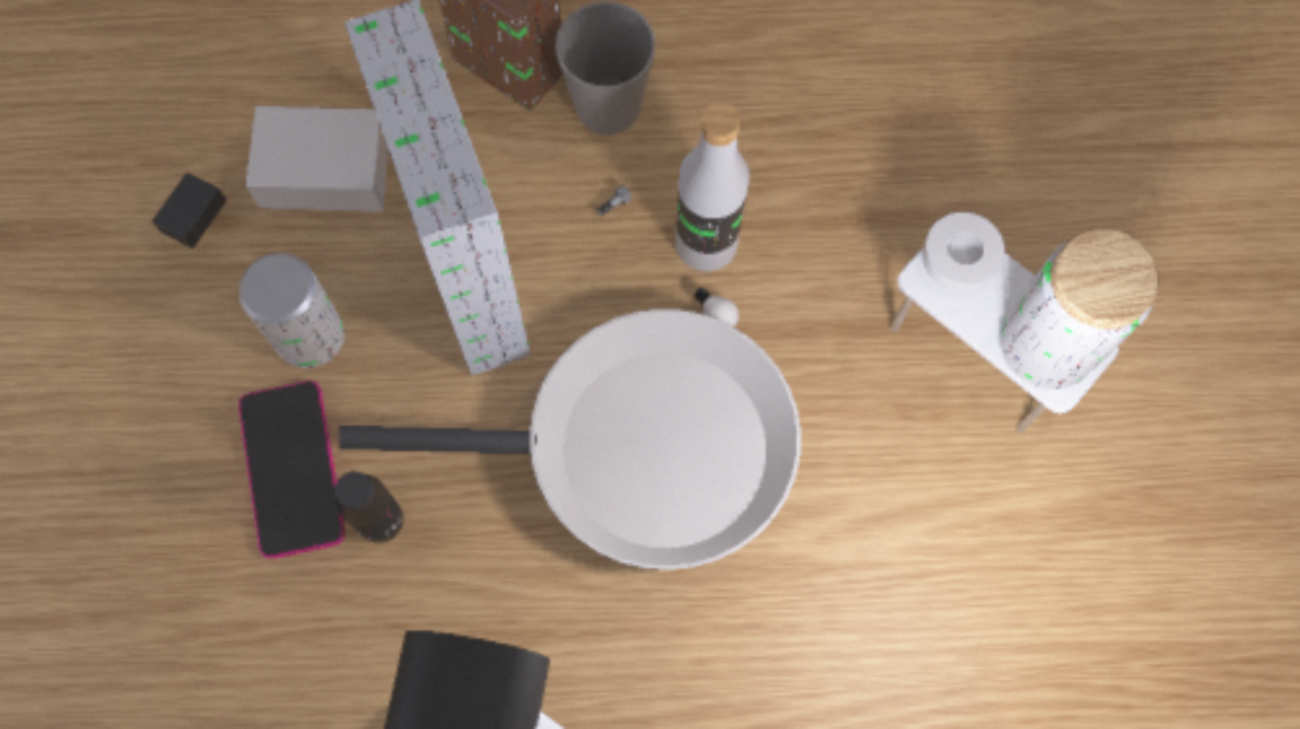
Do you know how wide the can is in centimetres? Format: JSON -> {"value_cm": 6.2}
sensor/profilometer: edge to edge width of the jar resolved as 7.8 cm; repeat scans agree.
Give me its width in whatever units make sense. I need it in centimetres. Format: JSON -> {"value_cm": 7.8}
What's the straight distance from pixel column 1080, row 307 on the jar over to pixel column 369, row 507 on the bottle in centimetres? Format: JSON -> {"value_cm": 54.7}
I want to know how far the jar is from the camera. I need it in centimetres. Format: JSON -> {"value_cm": 90.8}
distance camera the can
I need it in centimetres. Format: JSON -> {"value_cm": 103.6}
